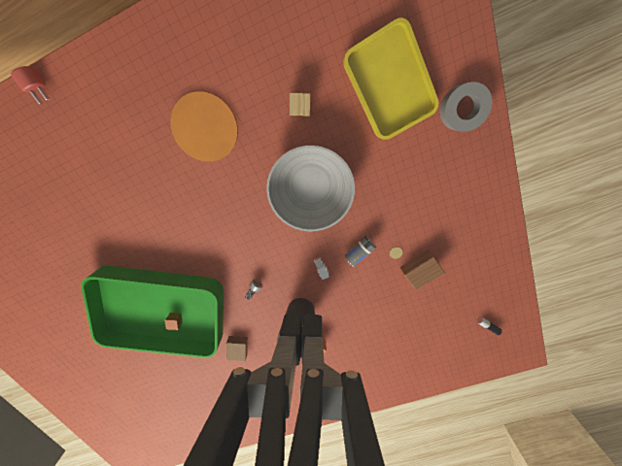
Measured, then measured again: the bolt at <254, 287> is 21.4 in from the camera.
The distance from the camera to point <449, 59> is 16.4 in.
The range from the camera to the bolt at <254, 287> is 21.4 in.
